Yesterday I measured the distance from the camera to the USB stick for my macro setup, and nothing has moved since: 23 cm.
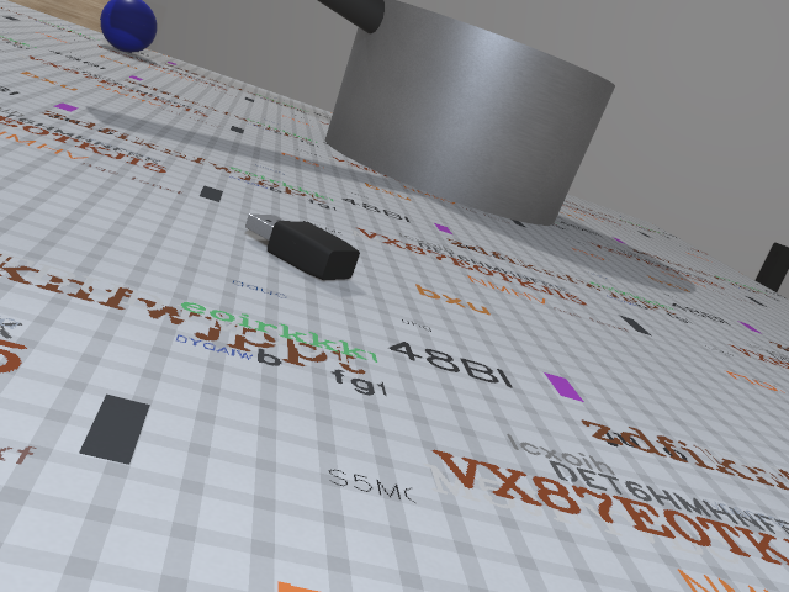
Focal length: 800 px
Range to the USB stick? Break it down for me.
Distance from the camera ~ 23.0 cm (your figure)
So the depth is 23.0 cm.
